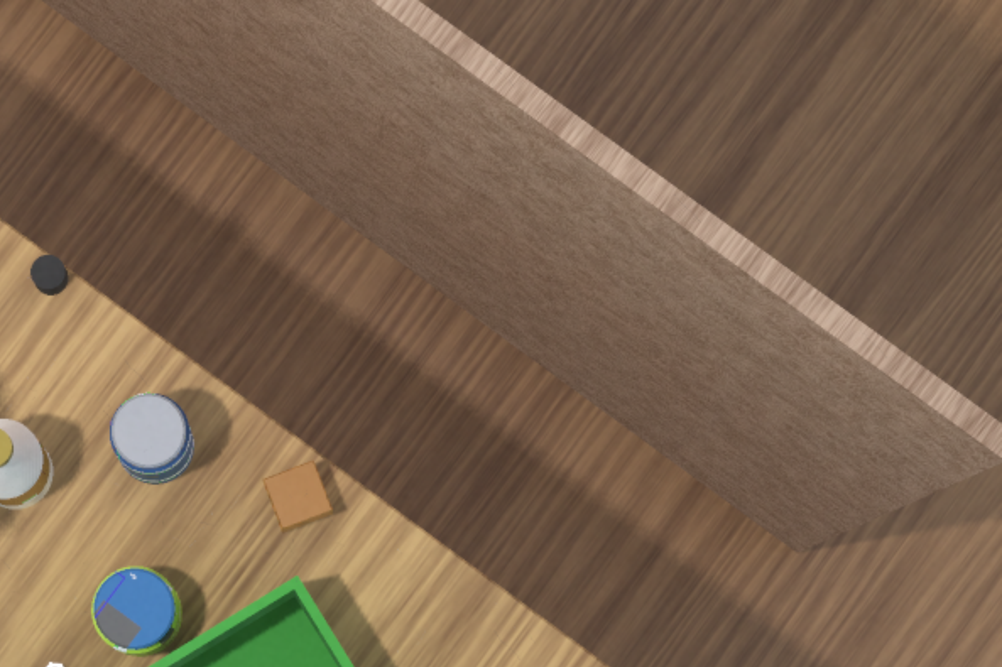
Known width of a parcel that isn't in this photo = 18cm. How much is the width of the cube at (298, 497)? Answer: The cube at (298, 497): about 4cm.
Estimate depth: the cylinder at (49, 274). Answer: 292cm, roughly.
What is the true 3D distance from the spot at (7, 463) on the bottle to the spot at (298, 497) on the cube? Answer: roughly 27cm
